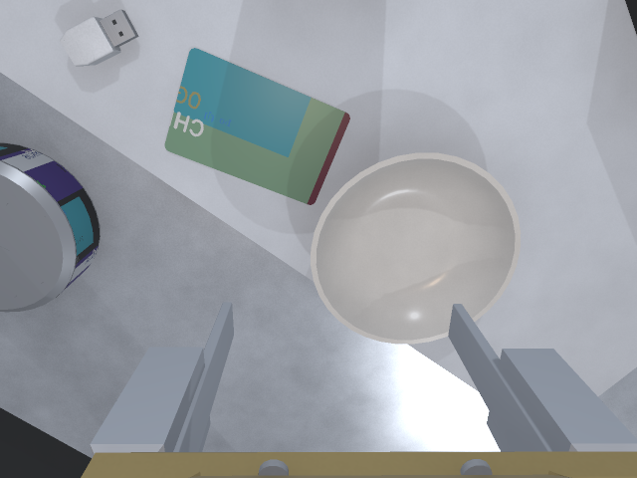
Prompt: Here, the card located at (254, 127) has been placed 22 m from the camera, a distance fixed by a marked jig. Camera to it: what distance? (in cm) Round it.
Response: 22 m can't be right. It looks like about 22 cm.

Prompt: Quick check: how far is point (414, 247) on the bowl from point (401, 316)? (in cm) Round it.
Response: 4 cm.

